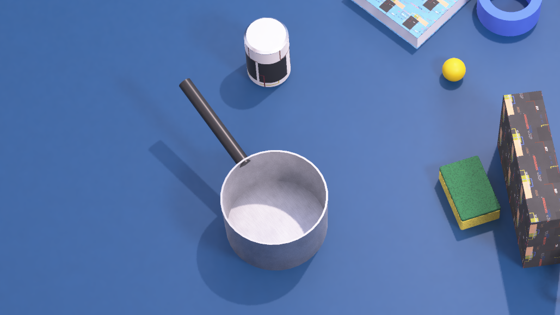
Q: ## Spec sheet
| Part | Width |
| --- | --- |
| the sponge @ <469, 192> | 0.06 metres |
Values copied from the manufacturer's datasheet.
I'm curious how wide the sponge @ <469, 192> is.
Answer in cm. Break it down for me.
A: Real span = 6.0 cm, as given
There's nothing to calculate: the width is 6.0 cm.
